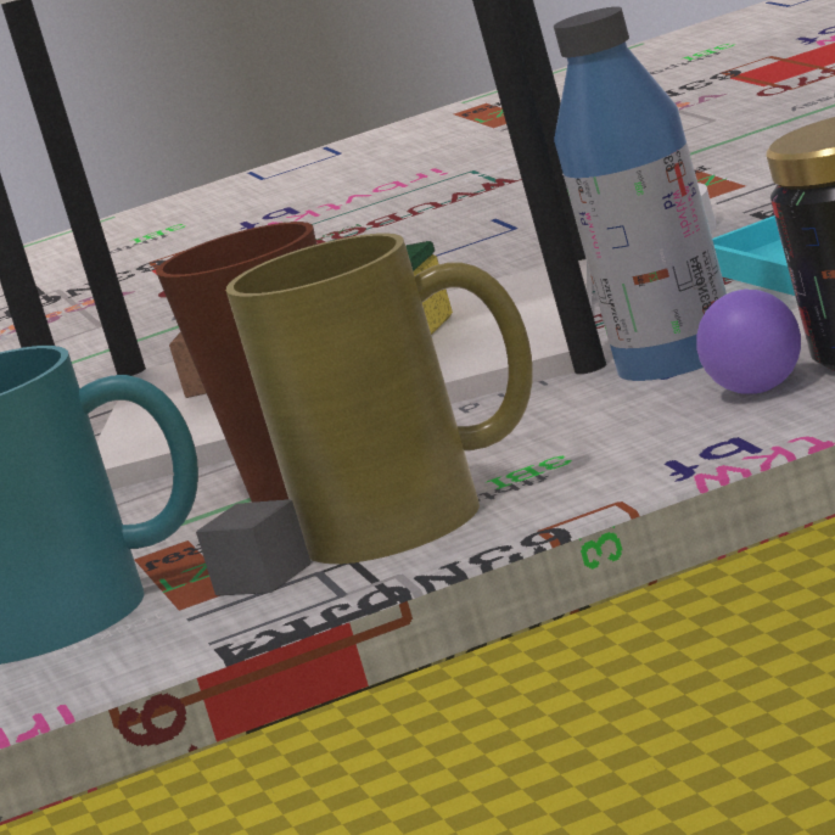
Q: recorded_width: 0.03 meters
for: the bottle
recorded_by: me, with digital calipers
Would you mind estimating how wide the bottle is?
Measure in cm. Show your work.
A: Actual span ≈ 3.0 cm (from the question)
So the width is 3.0 cm.
